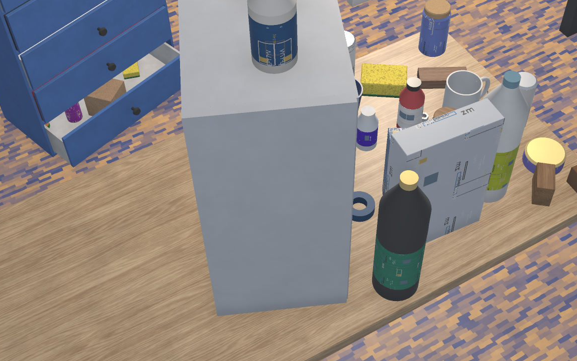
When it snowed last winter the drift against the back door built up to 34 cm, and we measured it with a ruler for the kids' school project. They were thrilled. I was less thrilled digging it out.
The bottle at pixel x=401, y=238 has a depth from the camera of 141 cm.
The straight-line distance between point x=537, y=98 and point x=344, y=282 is 164 cm.
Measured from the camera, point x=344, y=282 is 151 cm away.
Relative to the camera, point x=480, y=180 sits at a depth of 156 cm.
